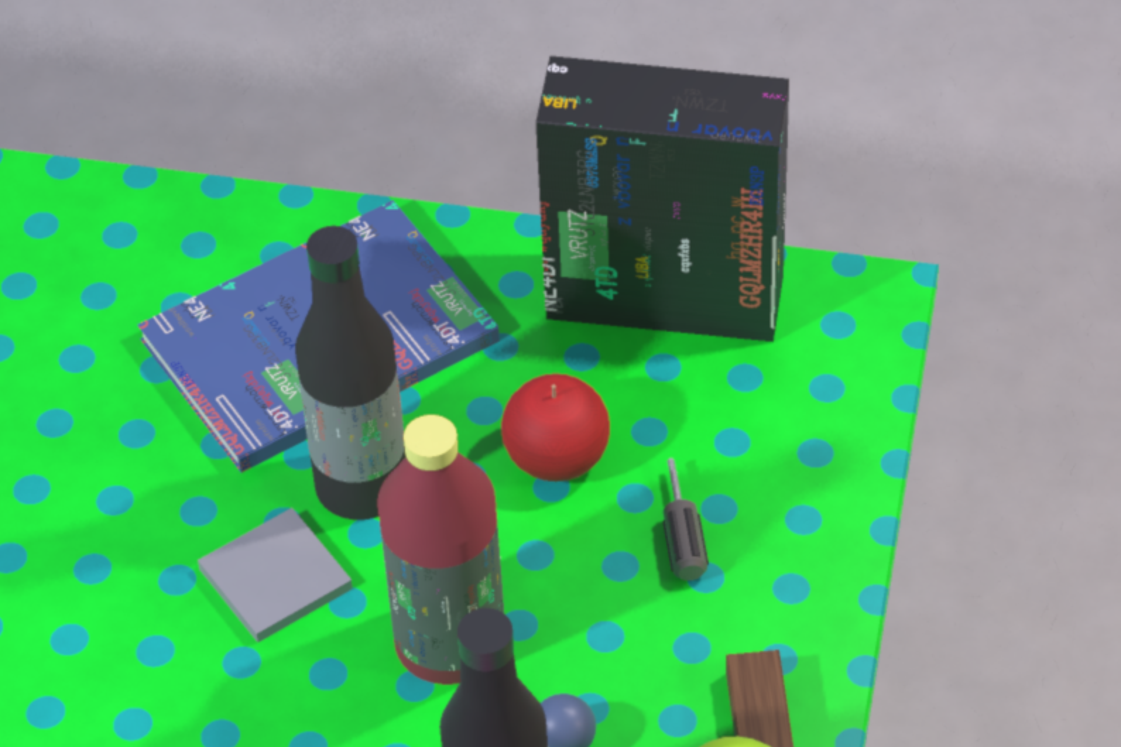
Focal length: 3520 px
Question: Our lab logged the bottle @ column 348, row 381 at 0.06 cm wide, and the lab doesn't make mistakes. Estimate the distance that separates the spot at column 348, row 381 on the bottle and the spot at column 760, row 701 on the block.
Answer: Roughly 0.31 meters

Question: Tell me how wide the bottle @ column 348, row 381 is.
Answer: About 0.06 meters, going by the photo. Is 0.06 cm a typo?

